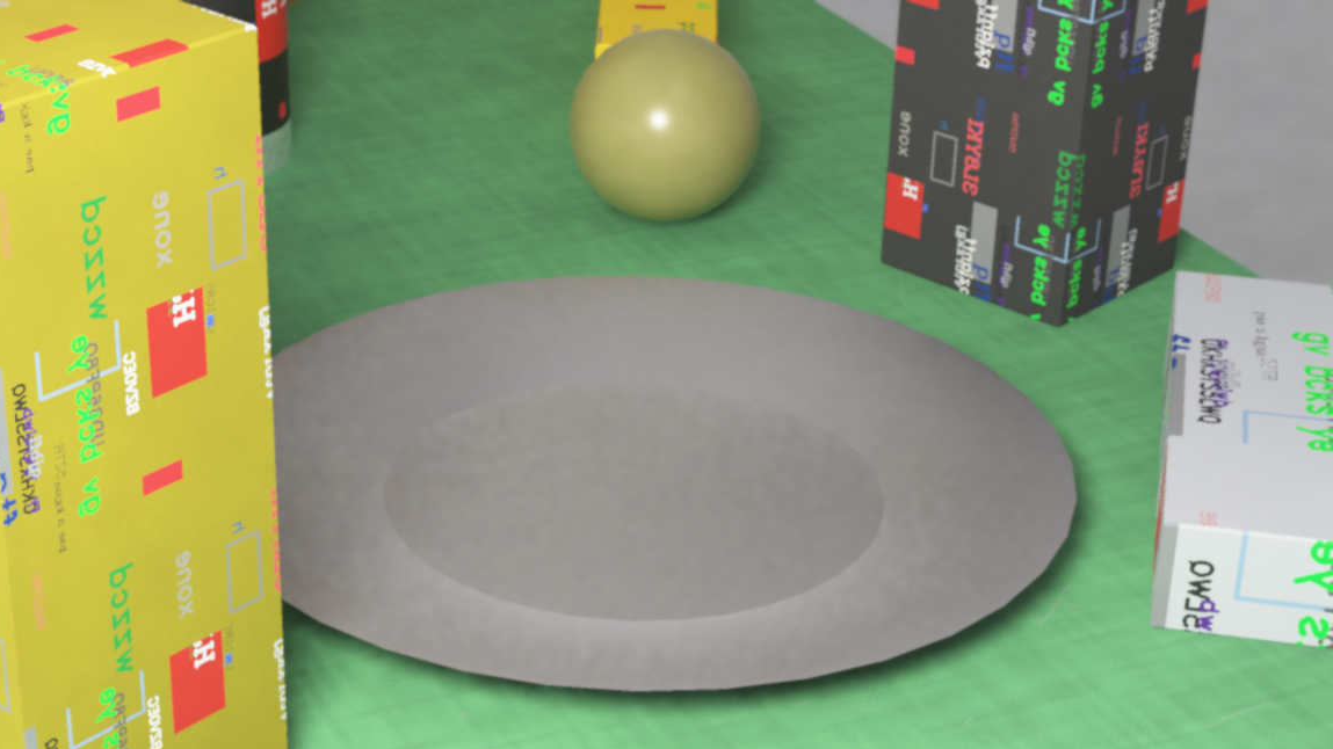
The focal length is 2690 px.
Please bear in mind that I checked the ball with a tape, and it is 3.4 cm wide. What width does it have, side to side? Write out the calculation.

Actual size = 3.4 cm (from the question)
So the width is 3.4 cm.
